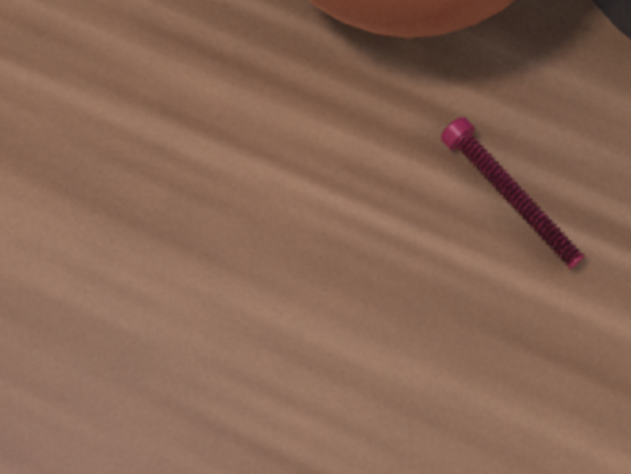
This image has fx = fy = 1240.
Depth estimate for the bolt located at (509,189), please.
16.7 centimeters.
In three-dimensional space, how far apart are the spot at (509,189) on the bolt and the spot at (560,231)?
0.9 centimeters.
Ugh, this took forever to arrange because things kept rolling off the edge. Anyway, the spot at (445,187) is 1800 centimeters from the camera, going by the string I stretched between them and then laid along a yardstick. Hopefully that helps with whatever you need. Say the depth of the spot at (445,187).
That 1800 centimeters doesn't fit this picture. I'd estimate 17.1 centimeters.
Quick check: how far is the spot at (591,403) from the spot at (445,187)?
3.5 centimeters.
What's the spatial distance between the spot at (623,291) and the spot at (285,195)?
4.8 centimeters.
